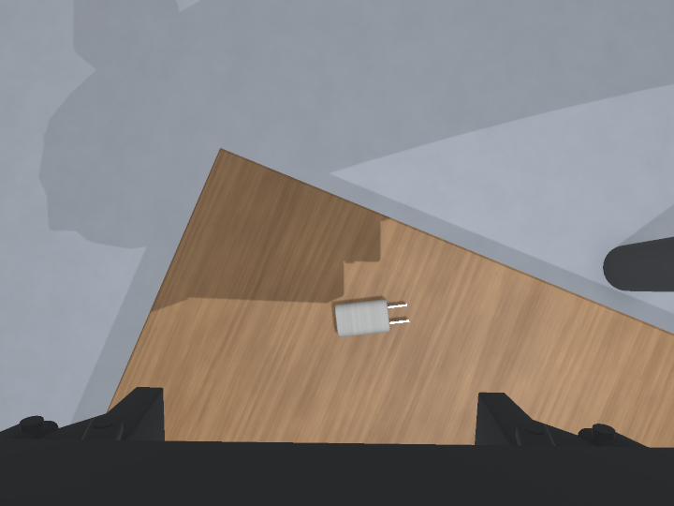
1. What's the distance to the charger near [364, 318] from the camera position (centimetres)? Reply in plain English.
The depth is 43.7 cm.
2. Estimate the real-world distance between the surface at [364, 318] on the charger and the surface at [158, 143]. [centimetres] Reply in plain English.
Close to 88.7 cm.
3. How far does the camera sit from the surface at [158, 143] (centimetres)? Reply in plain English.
About 117.4 cm.
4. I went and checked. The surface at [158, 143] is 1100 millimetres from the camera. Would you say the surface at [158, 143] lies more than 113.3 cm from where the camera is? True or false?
false
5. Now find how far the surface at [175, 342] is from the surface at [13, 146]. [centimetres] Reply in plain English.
It comes to 91.6 cm.
